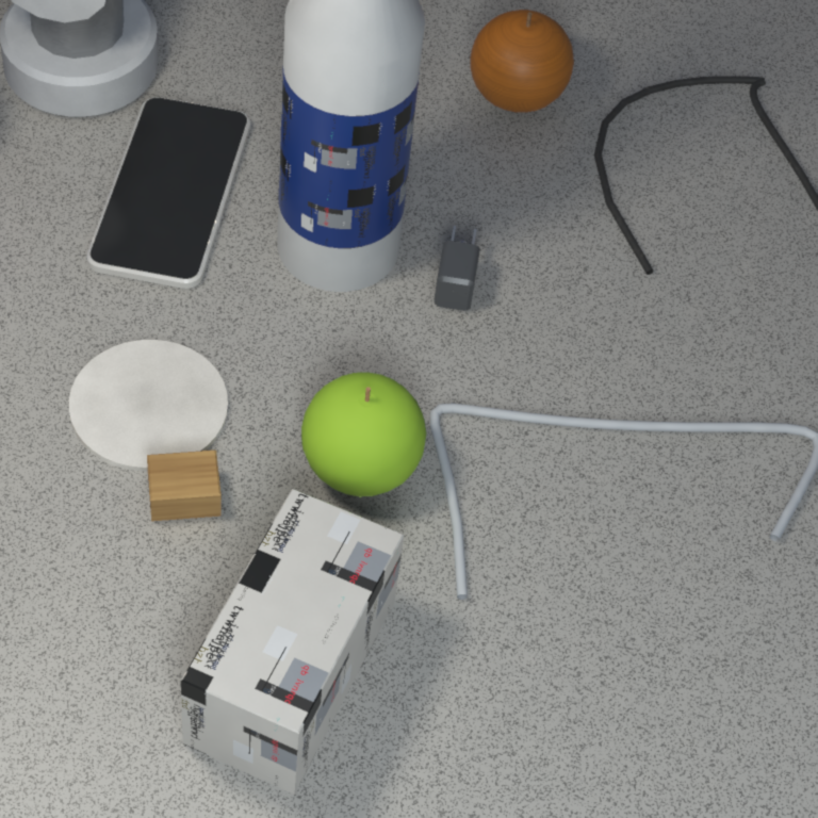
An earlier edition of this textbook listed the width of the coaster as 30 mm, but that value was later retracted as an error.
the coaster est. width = 91 mm
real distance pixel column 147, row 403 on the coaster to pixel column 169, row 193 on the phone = 160 mm
